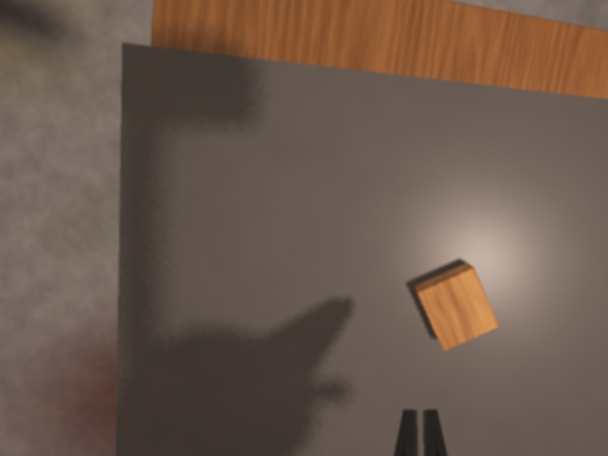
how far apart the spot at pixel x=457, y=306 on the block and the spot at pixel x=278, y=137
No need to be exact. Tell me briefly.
roughly 6 inches

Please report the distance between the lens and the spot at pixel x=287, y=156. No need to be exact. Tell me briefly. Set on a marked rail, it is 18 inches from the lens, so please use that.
Depth: 18 inches.

